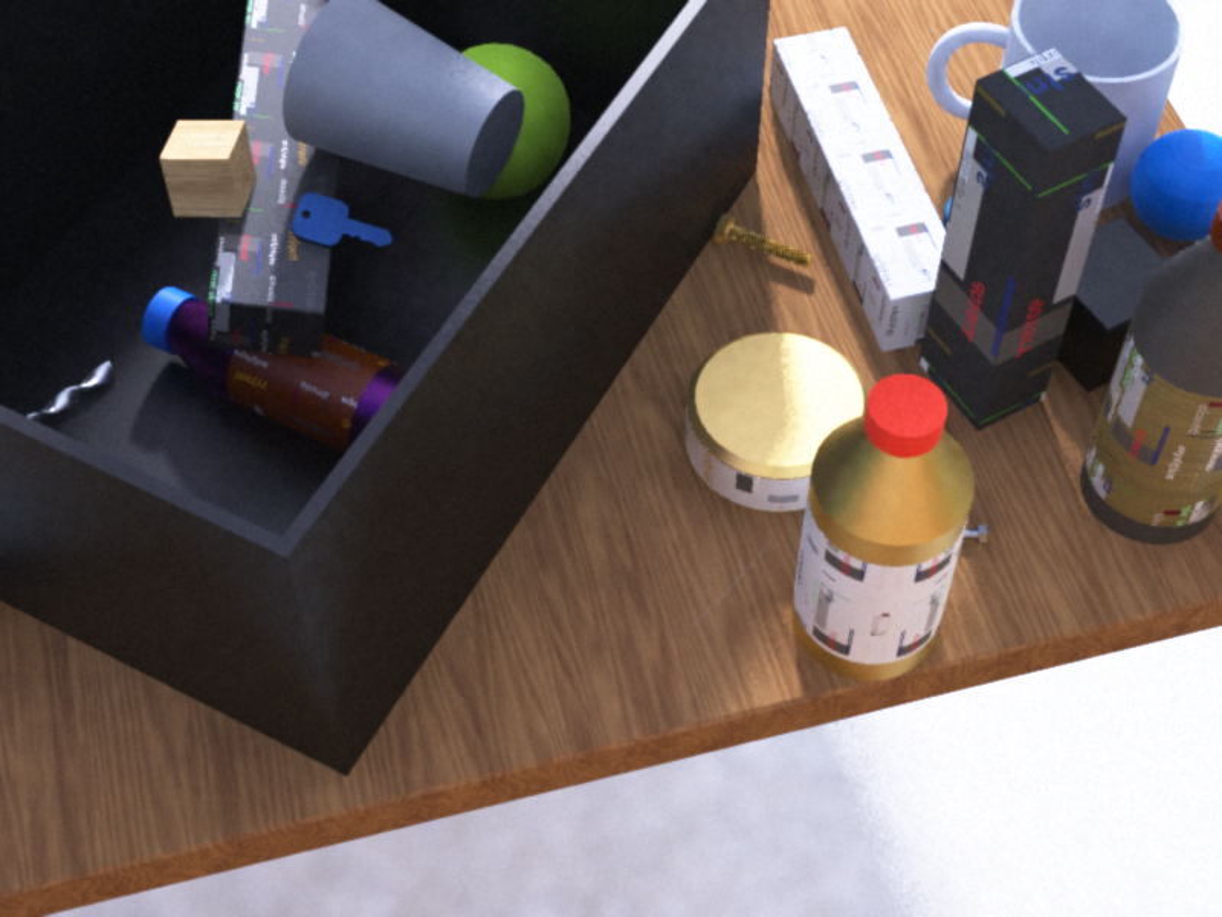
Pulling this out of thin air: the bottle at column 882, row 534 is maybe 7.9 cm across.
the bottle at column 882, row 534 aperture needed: 6.3 cm.
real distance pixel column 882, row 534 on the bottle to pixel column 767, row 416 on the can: 14.2 cm.
